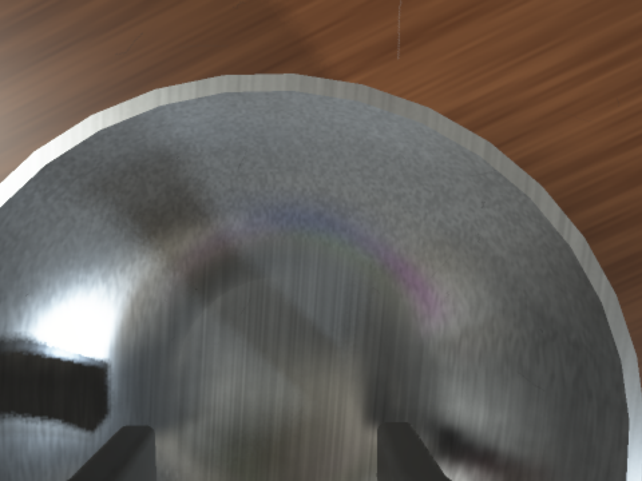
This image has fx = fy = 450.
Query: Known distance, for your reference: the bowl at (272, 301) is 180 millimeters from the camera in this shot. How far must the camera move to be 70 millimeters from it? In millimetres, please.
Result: It works out to 110 millimeters.
